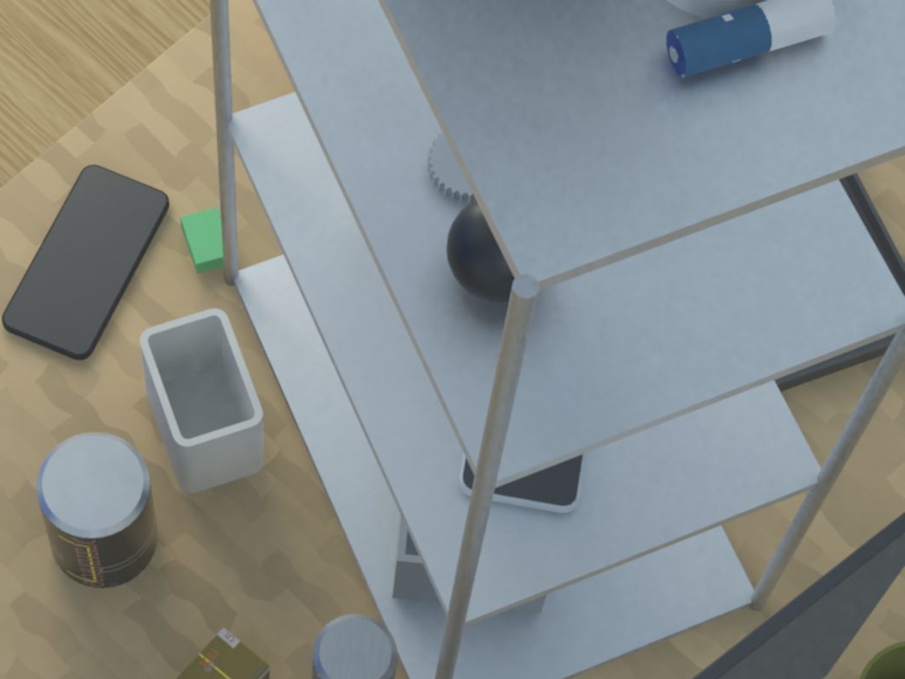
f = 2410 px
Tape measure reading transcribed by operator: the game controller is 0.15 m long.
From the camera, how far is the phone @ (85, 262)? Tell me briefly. The camera is separated from the phone @ (85, 262) by 1.75 m.
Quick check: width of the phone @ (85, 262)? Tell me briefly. The physical width of the phone @ (85, 262) comes out to 0.07 m.
